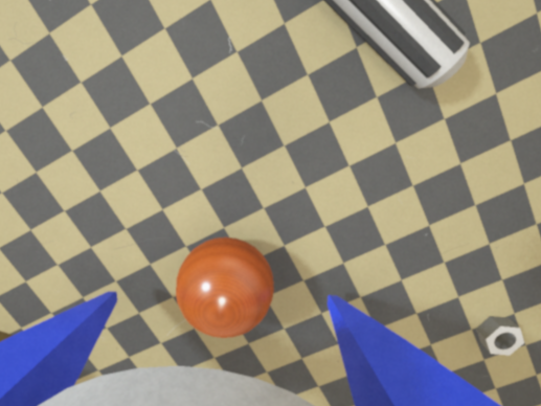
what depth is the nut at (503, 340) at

138 mm

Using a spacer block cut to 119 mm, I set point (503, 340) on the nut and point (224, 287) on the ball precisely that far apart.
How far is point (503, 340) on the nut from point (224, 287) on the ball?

119 mm

